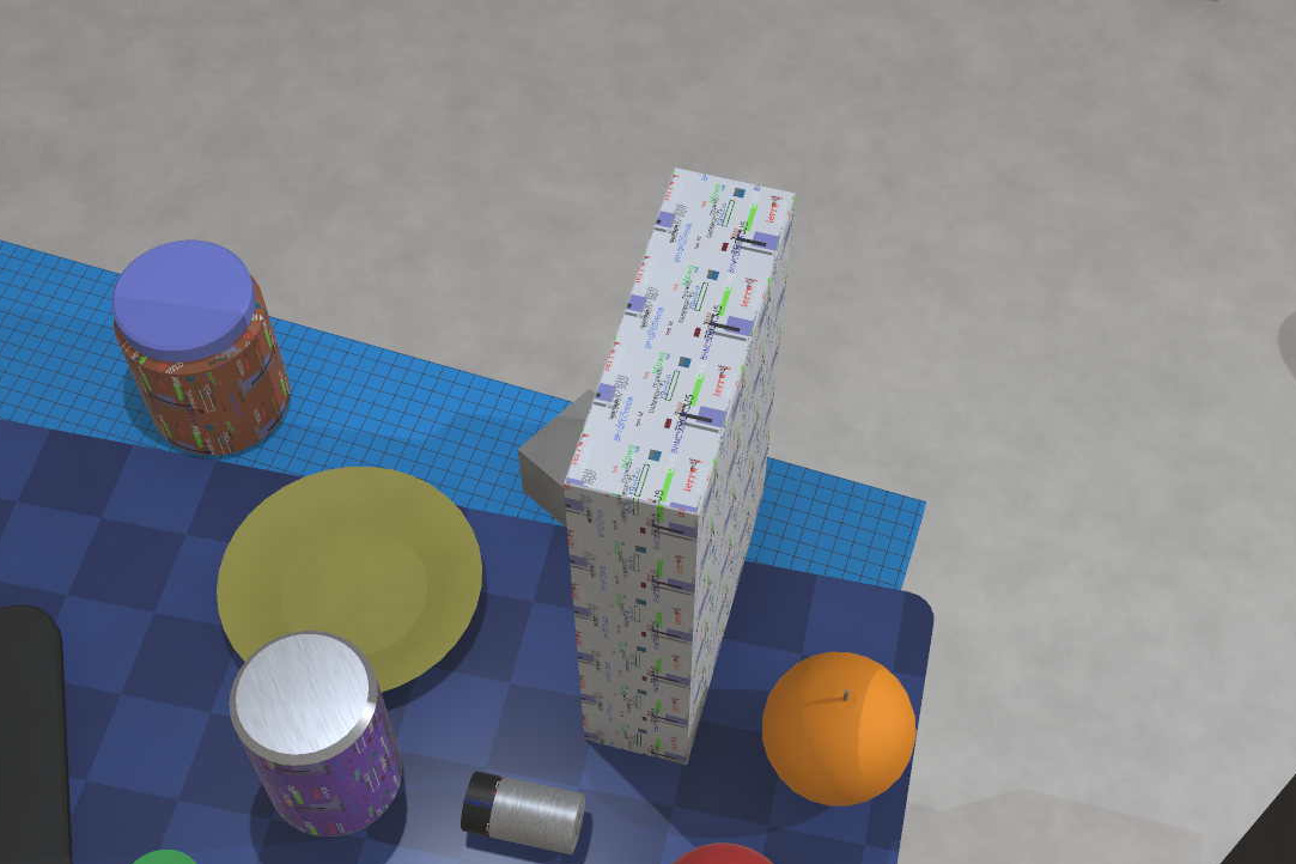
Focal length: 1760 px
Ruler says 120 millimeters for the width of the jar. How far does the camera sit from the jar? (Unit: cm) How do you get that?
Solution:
Real size = 12.0 cm, as given
Endpoints: (132, 370), (271, 324)
Apparent size = sqrt((271 - 132)^2 + (370 - 324)^2) = 146 px
Distance from the camera = focal length * real size / apparent size = 1760 * 12.0 / 146 = 144.7 cm
